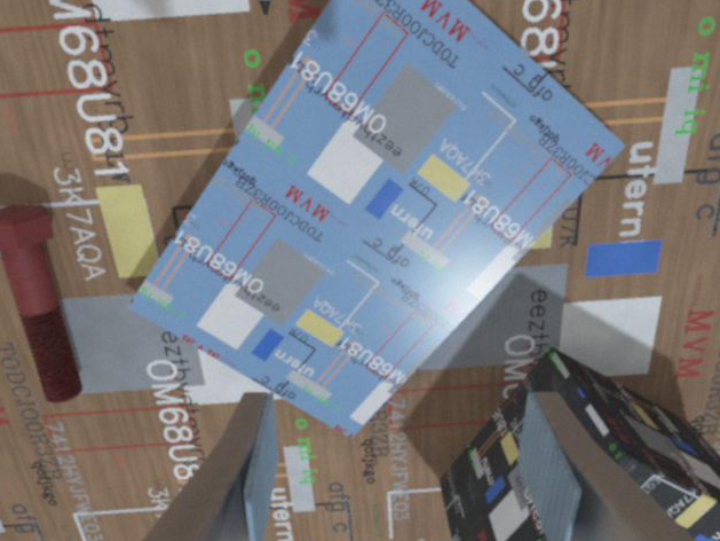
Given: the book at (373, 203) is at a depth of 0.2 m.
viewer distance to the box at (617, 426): 0.195 m
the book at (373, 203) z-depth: 0.2 m
